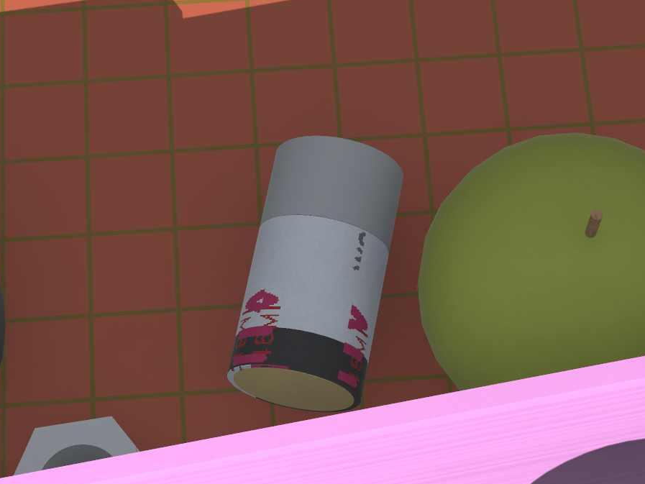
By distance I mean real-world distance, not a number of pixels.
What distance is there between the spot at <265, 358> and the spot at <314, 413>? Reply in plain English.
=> About 34 millimetres apart.
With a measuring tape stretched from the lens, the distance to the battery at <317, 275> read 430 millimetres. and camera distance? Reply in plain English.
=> According to the information above, 430 millimetres.
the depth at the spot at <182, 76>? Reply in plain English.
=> That's 487 millimetres.
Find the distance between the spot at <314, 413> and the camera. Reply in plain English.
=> The camera is 451 millimetres from the spot at <314, 413>.
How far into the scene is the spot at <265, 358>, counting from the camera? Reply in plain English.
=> 424 millimetres.
